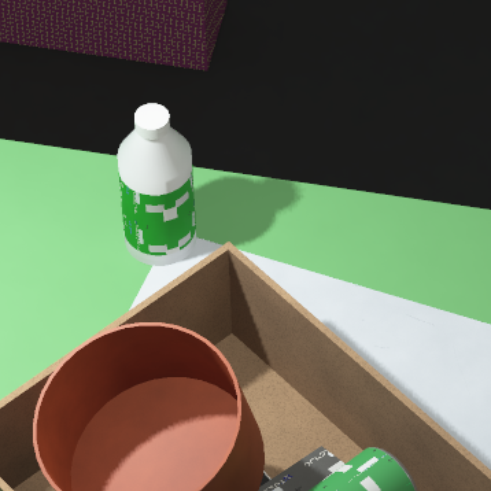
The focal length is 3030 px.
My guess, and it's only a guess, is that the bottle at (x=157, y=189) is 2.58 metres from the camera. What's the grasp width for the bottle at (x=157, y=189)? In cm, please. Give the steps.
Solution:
Depth ≈ 263.4 cm
Edges: (119, 187), (192, 182)
Size in pixels = √((192 − 119)² + (187 − 182)²) = 73 px
Real size = depth × size in pixels / focal length = 263.4 × 73 / 3030 = 6.3 cm
